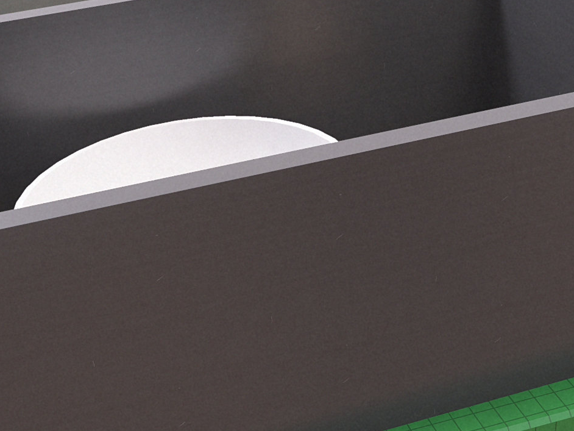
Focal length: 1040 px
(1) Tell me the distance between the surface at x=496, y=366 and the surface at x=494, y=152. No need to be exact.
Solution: 9 cm
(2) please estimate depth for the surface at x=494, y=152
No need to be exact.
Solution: 35 cm
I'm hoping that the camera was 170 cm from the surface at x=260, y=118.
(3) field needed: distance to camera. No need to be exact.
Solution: 49 cm
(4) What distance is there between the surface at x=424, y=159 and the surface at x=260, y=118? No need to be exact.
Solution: 16 cm
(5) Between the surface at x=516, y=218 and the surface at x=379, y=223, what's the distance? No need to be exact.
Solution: 5 cm
